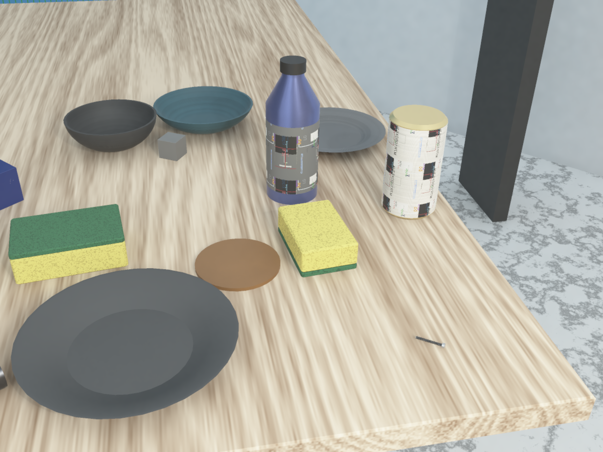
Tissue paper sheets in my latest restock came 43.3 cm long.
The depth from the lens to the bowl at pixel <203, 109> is 104.6 cm.
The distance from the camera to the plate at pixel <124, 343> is 59.7 cm.
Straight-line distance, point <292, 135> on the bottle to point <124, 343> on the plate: 30.7 cm.
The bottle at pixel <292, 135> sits 76.5 cm from the camera.
